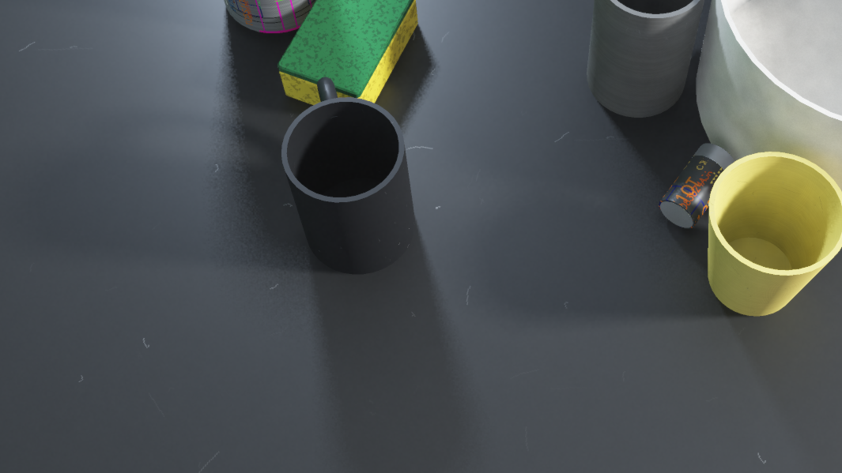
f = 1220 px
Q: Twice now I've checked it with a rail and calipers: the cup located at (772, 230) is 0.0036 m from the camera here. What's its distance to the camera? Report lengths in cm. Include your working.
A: 0.0036 m can't be right, so I'll go by the picture.
Physical size ≈ 9.5 cm
Endpoints: (709, 283), (822, 169)
Apparent size = √((822 − 709)² + (283 − 169)²) = 161 px
Distance = focal length × physical size / apparent size = 1220 × 9.5 / 161 = 72.0 cm
